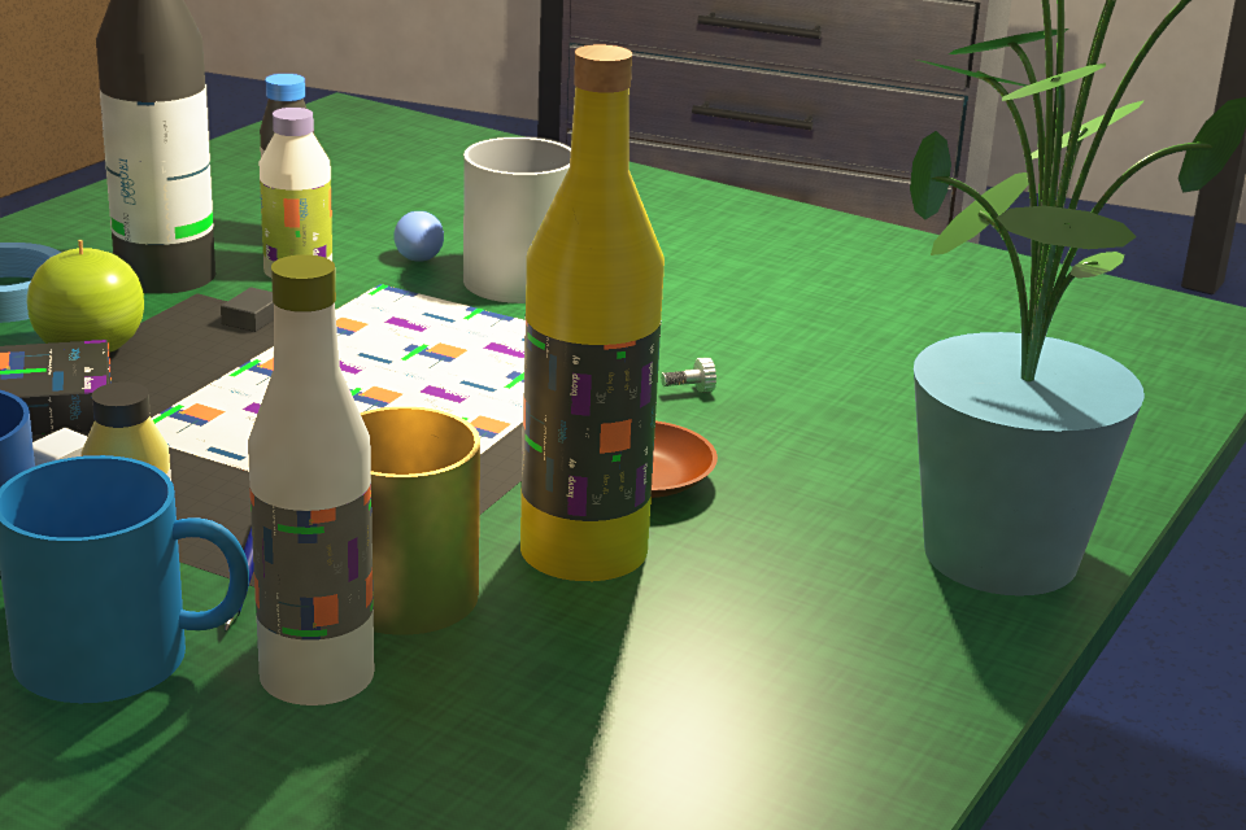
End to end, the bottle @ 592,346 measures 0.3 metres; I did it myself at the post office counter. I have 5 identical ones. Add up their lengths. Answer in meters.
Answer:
1.5 metres
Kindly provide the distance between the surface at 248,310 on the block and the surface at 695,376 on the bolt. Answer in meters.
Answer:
0.32 metres
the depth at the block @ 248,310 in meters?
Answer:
1.36 metres
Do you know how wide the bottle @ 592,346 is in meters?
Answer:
0.07 metres
